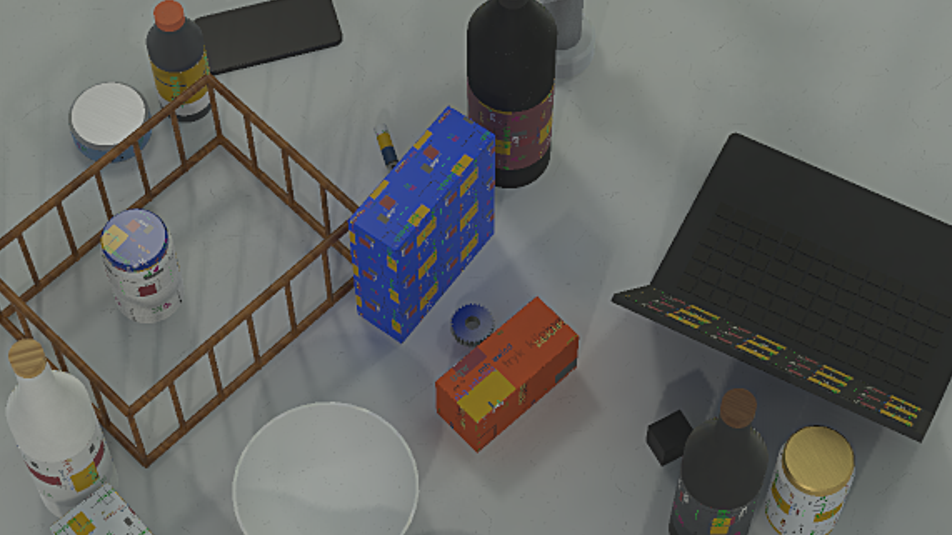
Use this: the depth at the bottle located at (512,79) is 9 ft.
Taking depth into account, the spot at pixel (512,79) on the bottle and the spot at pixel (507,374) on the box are 1 ft apart.
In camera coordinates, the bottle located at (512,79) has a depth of 9 ft.
